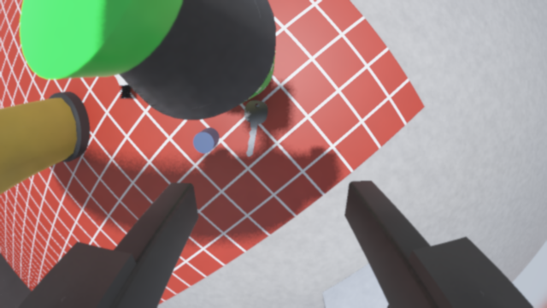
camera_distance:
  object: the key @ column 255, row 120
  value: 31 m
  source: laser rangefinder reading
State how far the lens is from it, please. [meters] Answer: It looks closer to 0.217 m, so I'd double-check that 31 m.
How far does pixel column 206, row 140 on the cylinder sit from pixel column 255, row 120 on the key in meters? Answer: 0.05 m
